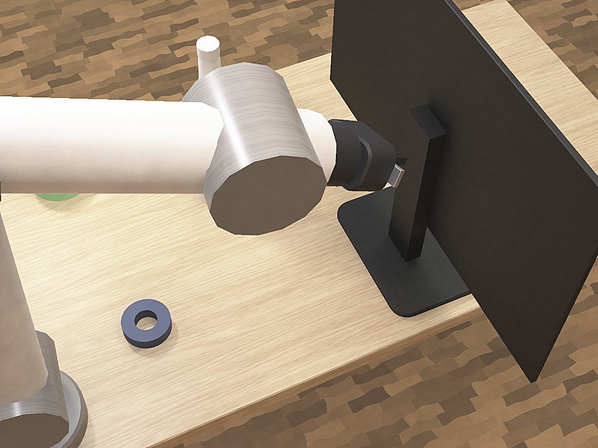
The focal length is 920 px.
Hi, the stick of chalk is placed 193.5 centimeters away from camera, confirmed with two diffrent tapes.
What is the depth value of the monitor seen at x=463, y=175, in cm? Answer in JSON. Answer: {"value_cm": 113.9}
